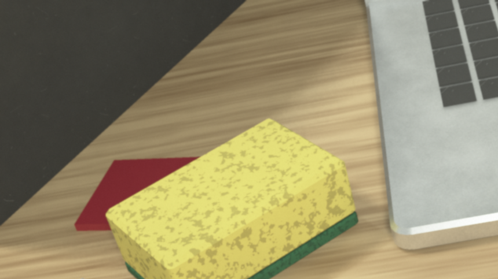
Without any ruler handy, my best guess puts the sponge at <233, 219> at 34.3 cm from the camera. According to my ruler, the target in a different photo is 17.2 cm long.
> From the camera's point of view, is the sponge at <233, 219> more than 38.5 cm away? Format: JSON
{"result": true}
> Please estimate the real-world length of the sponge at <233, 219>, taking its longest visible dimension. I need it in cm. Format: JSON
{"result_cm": 10.5}
